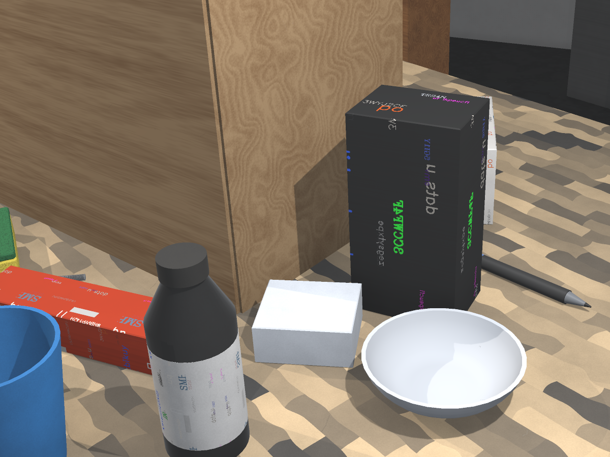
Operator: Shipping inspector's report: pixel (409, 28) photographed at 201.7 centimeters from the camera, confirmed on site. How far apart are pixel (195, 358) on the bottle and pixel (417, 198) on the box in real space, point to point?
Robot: 18.1 centimeters
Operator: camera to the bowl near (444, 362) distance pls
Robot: 54.6 centimeters
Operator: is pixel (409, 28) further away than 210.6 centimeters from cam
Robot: no
